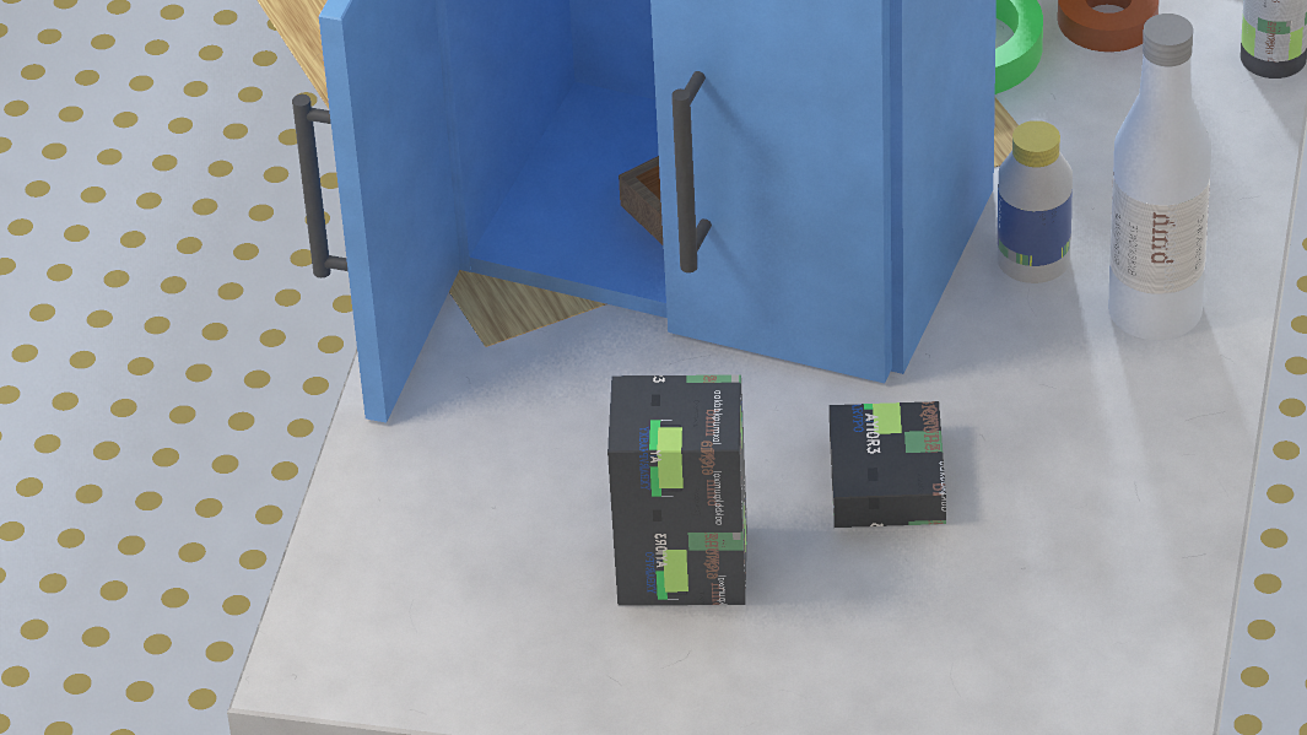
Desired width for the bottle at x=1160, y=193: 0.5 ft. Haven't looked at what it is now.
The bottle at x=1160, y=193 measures 0.2 ft across.
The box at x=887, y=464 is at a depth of 9.2 ft.
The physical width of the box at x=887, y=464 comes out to 0.2 ft.
